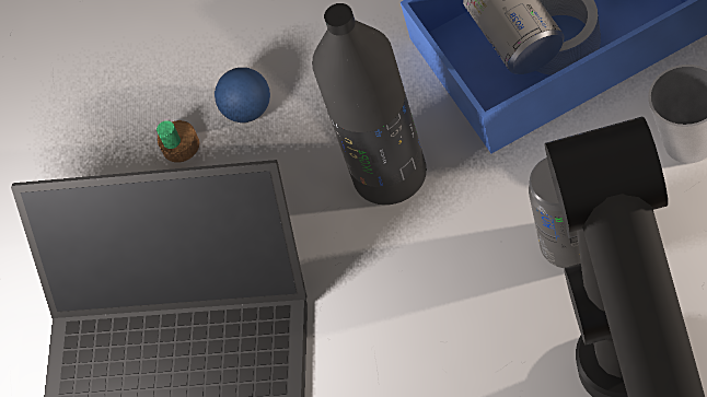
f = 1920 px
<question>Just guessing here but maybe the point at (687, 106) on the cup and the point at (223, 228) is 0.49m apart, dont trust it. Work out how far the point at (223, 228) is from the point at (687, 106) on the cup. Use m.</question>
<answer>roughly 0.54 metres</answer>
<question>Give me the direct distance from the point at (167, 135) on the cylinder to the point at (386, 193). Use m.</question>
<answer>roughly 0.28 metres</answer>
